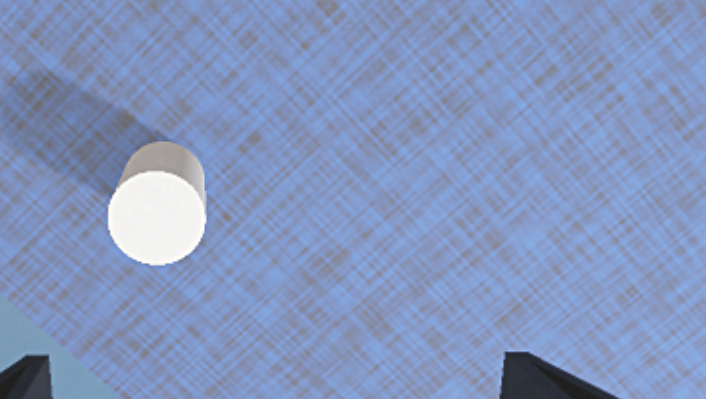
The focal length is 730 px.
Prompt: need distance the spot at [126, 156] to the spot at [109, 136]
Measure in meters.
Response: 0.009 m.

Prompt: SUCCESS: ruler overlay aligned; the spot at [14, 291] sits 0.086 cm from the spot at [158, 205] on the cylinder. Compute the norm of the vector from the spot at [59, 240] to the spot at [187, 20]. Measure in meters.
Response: 0.091 m.

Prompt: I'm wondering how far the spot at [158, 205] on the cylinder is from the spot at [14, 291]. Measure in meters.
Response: I think there's been a mix-up: it looks like 0.086 m, not 0.086 cm.

